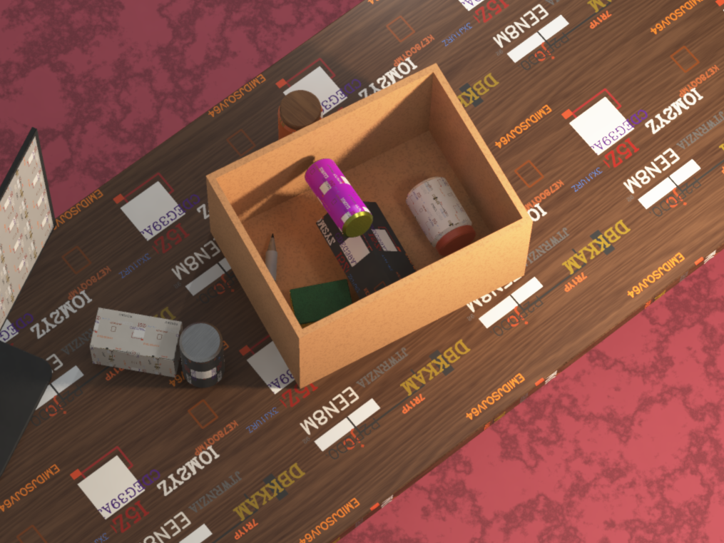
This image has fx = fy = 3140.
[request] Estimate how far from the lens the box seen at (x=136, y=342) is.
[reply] 4.82 meters
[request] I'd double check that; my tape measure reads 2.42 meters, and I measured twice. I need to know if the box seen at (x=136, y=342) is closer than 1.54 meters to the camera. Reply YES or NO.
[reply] NO
